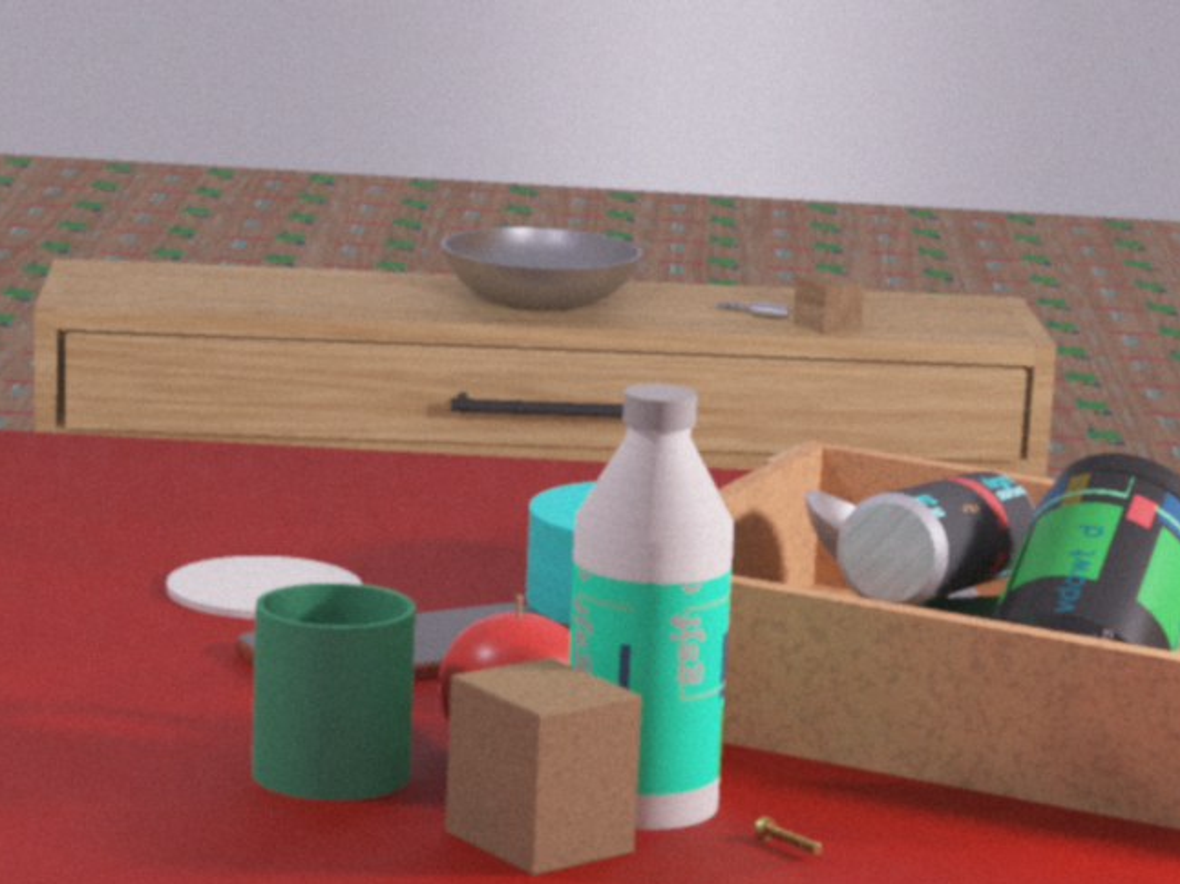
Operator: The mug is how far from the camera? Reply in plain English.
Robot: The depth of the mug is 166 cm.
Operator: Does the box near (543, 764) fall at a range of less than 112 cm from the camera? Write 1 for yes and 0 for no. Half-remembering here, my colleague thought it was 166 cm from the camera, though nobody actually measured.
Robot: 0
